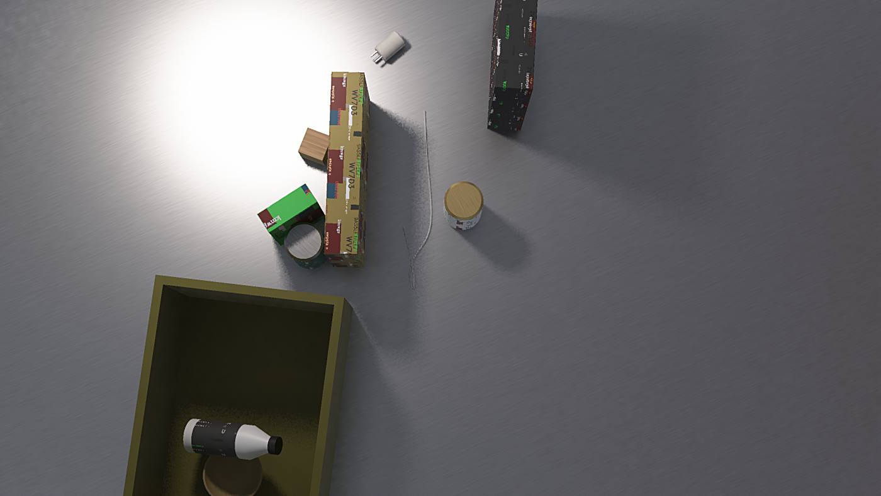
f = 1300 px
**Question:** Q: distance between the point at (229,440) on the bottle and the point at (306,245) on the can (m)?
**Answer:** 0.34 m

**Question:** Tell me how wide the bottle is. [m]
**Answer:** 0.06 m

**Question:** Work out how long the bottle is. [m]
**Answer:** 0.17 m

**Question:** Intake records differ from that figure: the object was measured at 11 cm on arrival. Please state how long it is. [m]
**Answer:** 0.11 m

